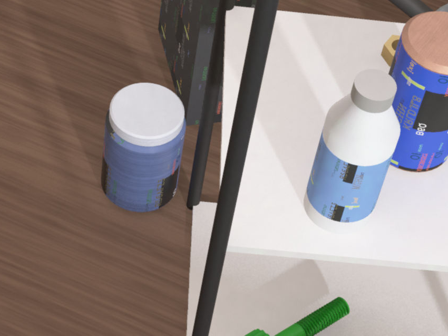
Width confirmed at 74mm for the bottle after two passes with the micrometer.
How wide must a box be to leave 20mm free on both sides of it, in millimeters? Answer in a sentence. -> Going by the figure you gave, it's 114mm.
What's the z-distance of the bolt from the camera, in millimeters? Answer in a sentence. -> The camera is 1731mm from the bolt.
